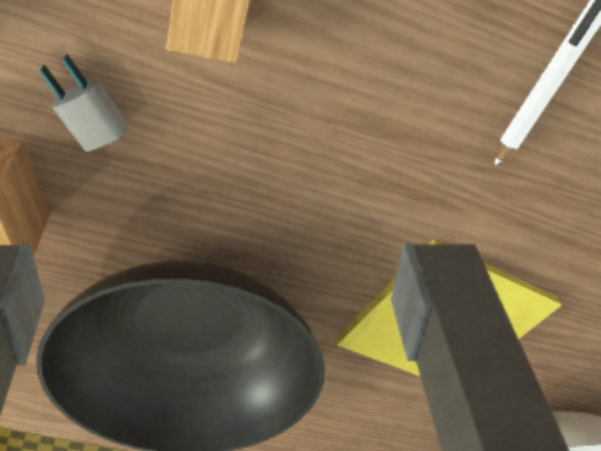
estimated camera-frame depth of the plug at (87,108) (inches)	11.2
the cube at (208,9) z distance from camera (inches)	9.6
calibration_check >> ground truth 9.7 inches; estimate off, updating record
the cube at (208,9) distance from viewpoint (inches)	9.7
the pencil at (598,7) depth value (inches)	11.1
